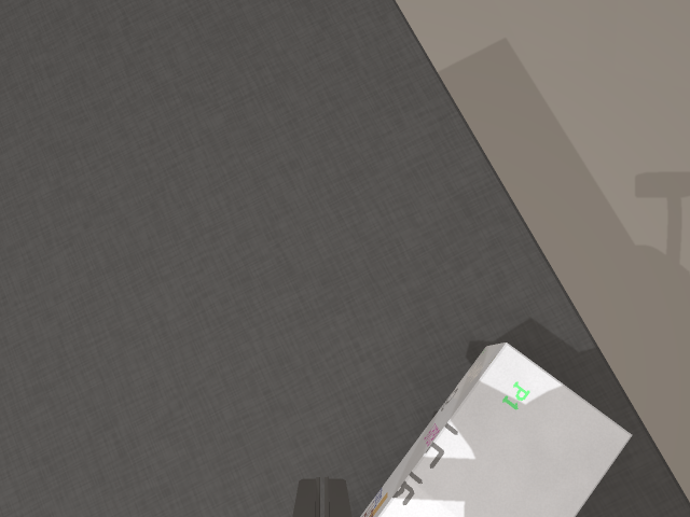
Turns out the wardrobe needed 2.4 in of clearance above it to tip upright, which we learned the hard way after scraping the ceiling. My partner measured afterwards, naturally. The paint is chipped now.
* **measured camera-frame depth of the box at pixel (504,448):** 9 in
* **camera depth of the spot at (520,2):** 49 in
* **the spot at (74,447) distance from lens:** 12 in
